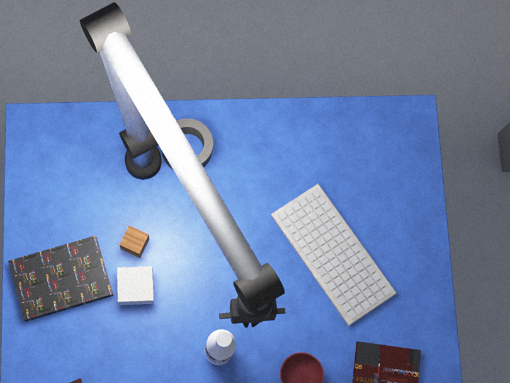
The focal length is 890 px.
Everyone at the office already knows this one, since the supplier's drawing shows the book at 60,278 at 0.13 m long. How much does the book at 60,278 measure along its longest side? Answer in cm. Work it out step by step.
True size = 13.0 cm (your figure)
Answer: 13.0 cm
